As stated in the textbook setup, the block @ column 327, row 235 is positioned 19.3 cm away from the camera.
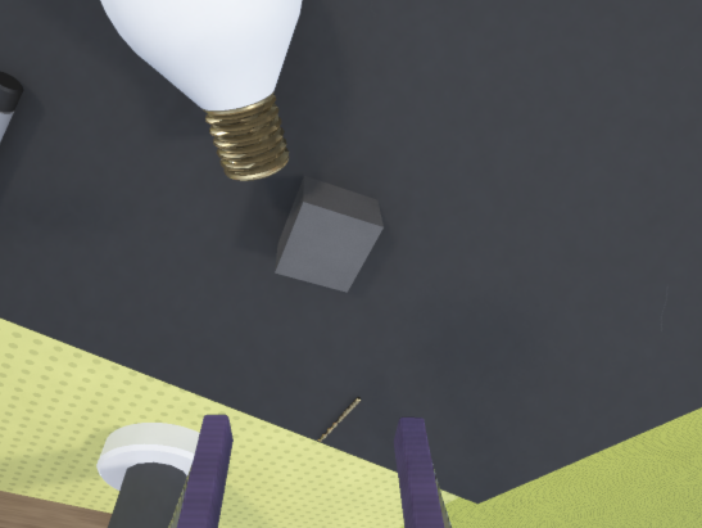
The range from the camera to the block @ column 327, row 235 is 19.3 cm.
